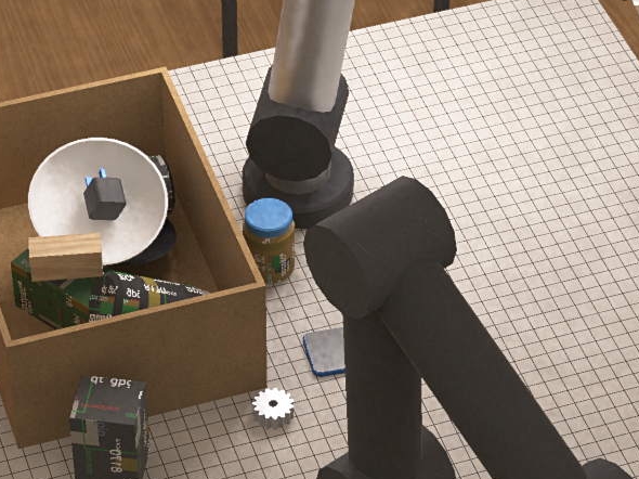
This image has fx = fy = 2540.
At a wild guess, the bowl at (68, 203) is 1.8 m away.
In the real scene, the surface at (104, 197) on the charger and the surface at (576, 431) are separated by 0.62 m, point to point.
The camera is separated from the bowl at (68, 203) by 3.04 m.
